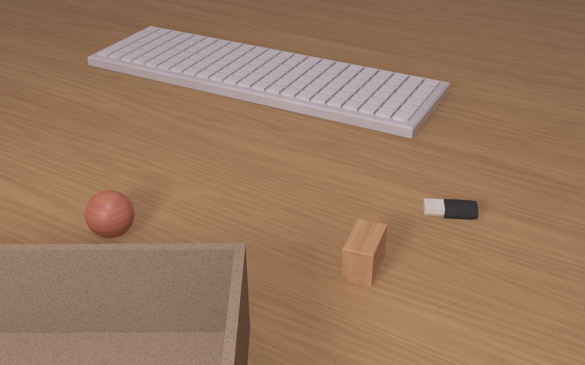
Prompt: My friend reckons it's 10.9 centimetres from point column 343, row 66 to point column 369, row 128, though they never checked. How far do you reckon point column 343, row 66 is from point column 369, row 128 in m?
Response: 0.137 m

